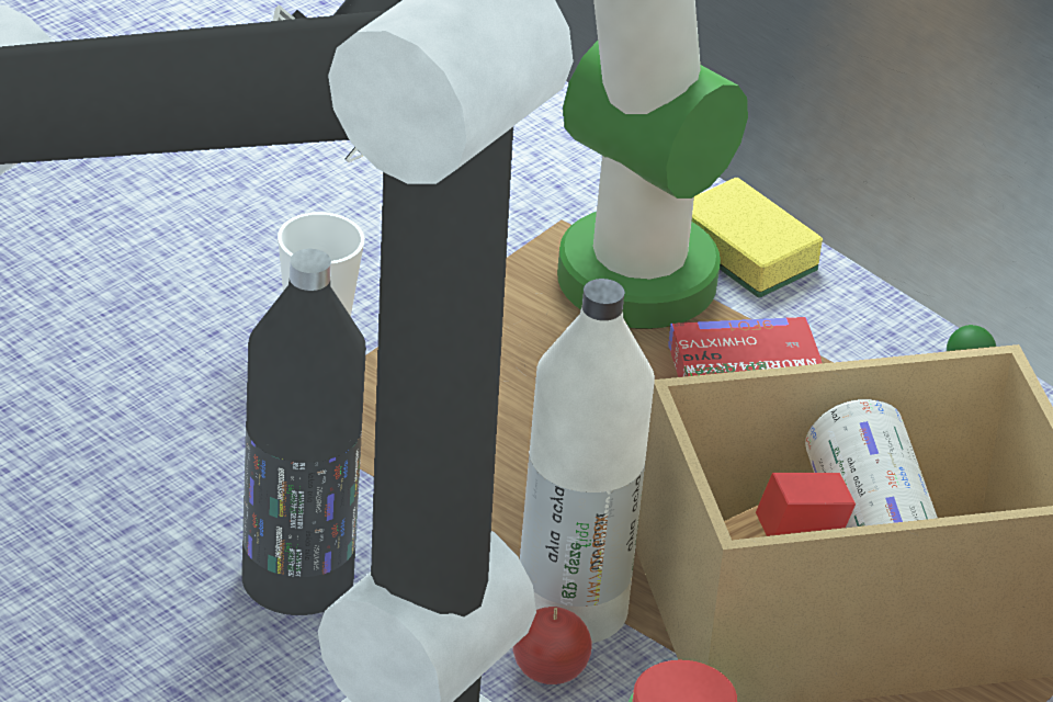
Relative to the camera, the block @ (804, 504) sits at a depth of 2.78m.
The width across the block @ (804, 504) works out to 0.04m.
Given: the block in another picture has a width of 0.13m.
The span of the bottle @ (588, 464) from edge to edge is 0.09m.
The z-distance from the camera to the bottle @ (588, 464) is 2.77m.
